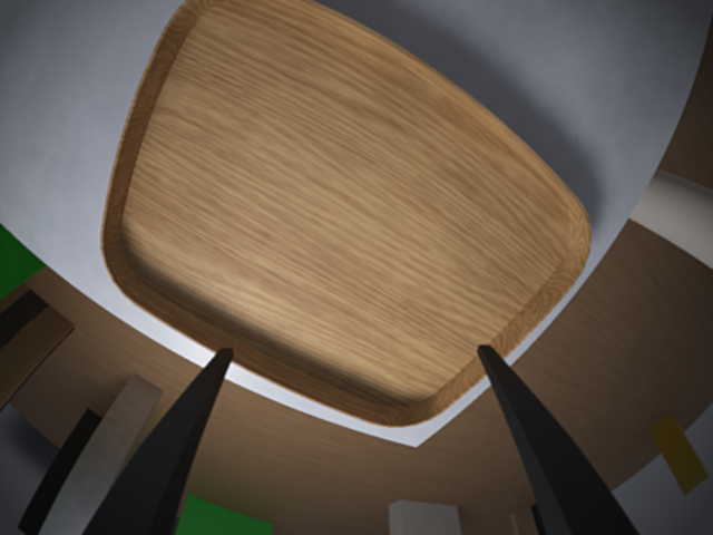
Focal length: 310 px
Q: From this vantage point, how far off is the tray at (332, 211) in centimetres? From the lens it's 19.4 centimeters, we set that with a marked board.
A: 19.4 centimeters
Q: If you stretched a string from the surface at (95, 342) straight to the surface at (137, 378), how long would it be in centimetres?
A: around 30.6 centimeters
